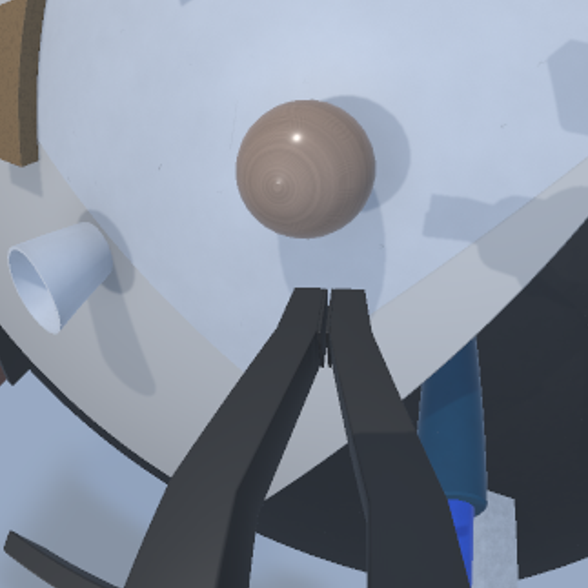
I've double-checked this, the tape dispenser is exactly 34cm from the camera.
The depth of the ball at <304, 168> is 12.8cm.
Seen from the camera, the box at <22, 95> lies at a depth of 22.9cm.
